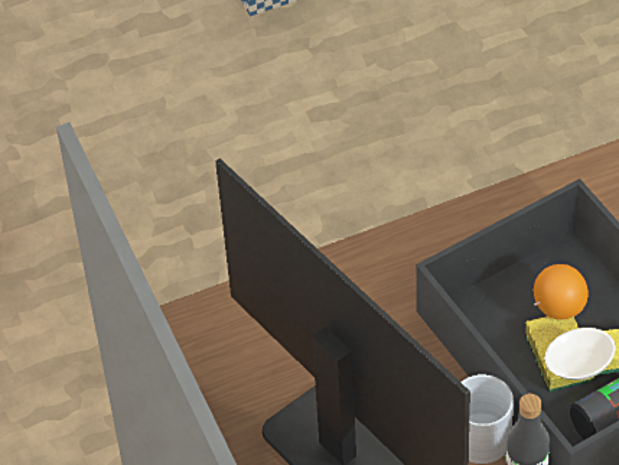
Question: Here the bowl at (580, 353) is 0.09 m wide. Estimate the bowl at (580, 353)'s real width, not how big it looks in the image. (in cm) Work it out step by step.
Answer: Actual size = 9.0 cm (as stated)
So the width is 9.0 cm.
